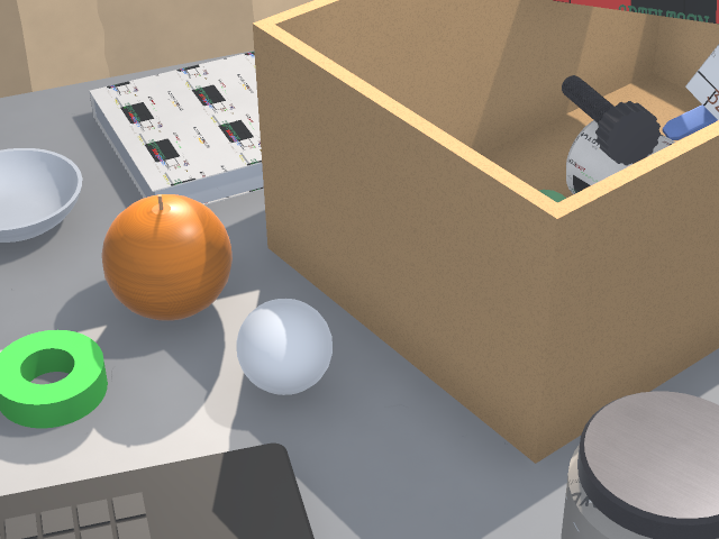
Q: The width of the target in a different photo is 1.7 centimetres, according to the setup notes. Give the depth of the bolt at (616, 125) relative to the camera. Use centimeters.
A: 88.9 centimetres from the camera.
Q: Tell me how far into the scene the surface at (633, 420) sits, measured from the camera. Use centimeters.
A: Maybe 63.2 centimetres.
